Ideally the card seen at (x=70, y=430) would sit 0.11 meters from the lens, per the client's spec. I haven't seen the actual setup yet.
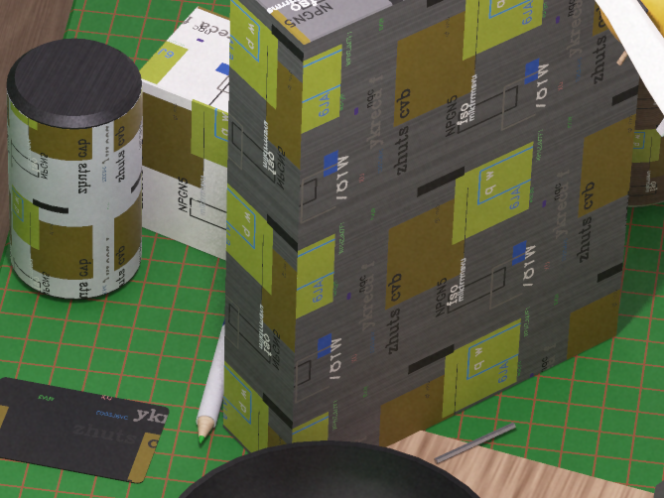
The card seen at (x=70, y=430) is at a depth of 2.52 meters.
